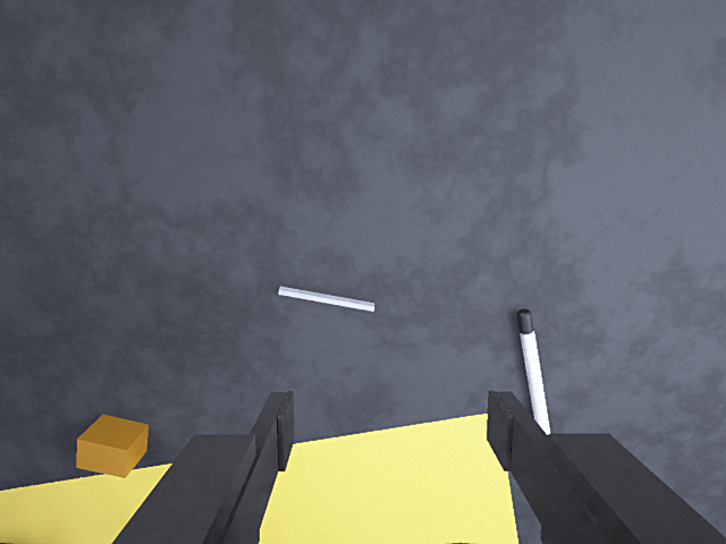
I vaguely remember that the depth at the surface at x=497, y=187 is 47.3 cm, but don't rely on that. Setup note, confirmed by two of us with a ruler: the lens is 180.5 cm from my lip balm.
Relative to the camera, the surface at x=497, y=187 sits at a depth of 22.9 cm.
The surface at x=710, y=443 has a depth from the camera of 27.5 cm.
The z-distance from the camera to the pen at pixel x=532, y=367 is 25.4 cm.
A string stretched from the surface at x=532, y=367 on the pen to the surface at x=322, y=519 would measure 20.8 cm.
